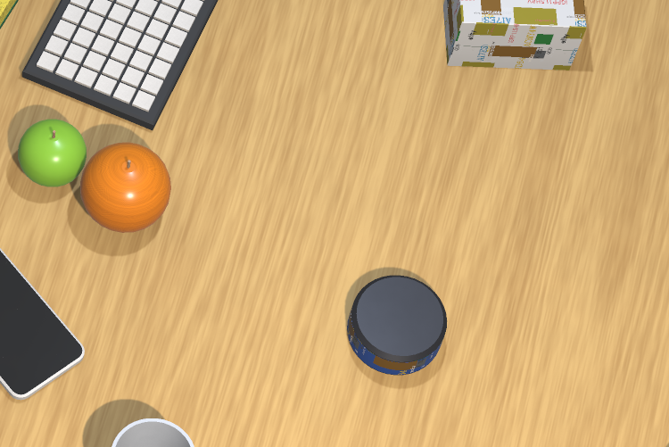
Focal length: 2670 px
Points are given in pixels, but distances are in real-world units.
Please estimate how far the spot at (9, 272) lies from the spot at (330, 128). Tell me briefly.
Close to 0.33 meters.
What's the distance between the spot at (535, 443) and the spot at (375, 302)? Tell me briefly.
Around 0.19 meters, point to point.
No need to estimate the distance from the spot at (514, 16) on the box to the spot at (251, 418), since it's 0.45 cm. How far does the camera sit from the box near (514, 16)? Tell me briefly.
2.45 meters from the camera.
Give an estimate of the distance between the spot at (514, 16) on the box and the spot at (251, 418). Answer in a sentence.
I think there's been a mix-up: it looks like 0.45 meters, not 0.45 cm.
